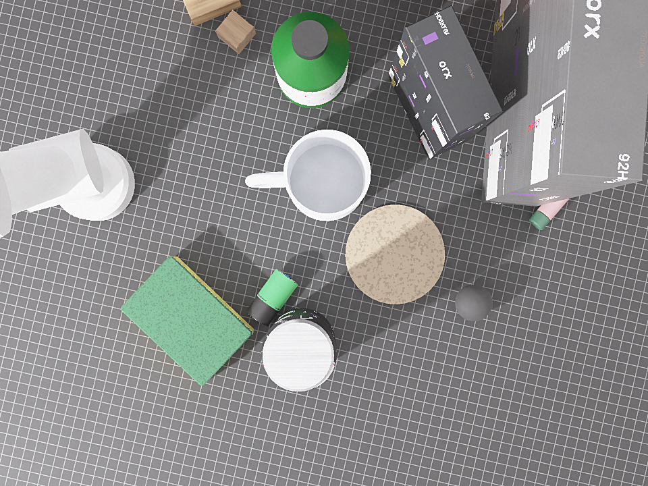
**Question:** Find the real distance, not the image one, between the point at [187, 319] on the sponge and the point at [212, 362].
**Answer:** The point at [187, 319] on the sponge and the point at [212, 362] are 1.8 in apart.

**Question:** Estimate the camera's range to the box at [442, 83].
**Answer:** The camera depth at the box at [442, 83] is 27 in.

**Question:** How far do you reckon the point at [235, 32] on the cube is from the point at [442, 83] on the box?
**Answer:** Going straight from the point at [235, 32] on the cube to the point at [442, 83] on the box covers 9.8 in.

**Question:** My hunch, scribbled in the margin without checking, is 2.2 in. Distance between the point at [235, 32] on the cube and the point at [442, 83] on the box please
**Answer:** The point at [235, 32] on the cube and the point at [442, 83] on the box are 9.8 in apart.

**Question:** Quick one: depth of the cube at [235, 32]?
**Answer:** The camera depth at the cube at [235, 32] is 33.3 in.

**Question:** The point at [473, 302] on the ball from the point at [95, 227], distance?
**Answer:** Taking depth into account, the point at [473, 302] on the ball and the point at [95, 227] are 14.6 in apart.

